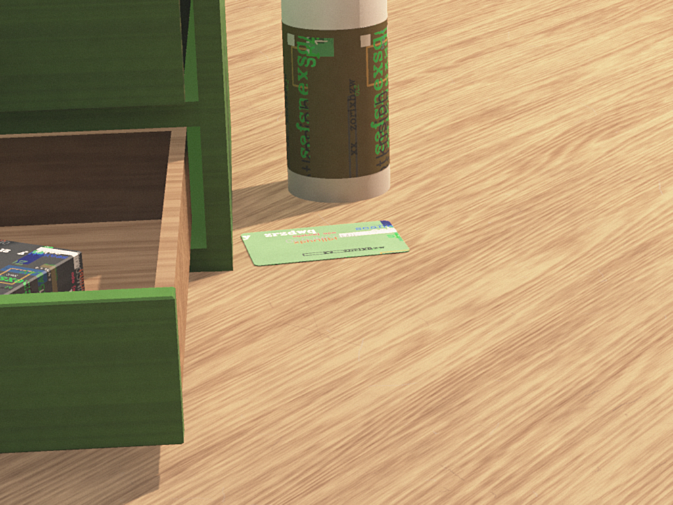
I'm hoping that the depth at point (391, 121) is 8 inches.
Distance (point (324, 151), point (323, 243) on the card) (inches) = 3.2
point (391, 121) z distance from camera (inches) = 46.5
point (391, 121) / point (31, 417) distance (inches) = 21.6
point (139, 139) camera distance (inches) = 36.6
